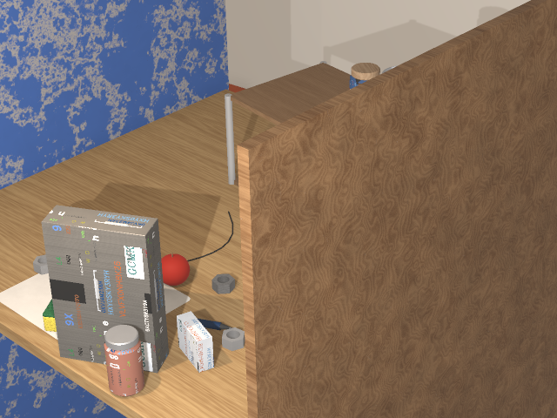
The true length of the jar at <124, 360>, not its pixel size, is 0.12 m.
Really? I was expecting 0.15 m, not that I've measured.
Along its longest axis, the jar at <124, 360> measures 0.12 m.
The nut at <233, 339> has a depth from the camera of 2.07 m.
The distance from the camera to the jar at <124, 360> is 1.92 m.
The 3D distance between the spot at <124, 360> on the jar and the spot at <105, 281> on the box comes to 0.14 m.
